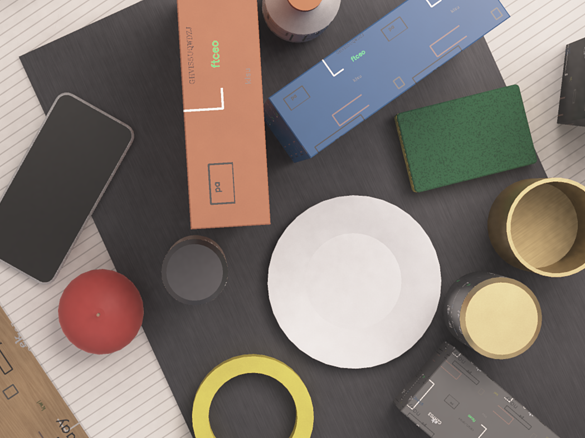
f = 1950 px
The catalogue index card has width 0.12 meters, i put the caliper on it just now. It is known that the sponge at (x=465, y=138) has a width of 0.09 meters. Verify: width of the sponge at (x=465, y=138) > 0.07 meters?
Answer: Yes
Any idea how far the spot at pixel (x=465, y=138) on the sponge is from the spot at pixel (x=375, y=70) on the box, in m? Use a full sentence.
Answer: The vector from the spot at pixel (x=465, y=138) on the sponge to the spot at pixel (x=375, y=70) on the box has a length of 0.35 meters.
